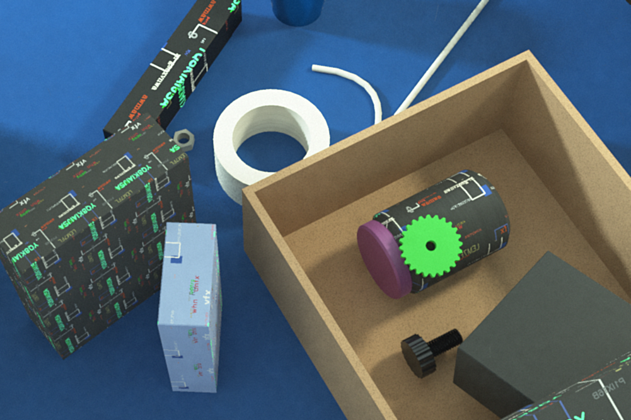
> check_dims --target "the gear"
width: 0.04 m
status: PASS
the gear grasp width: 0.04 m
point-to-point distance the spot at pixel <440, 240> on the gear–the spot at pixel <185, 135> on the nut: 0.24 m
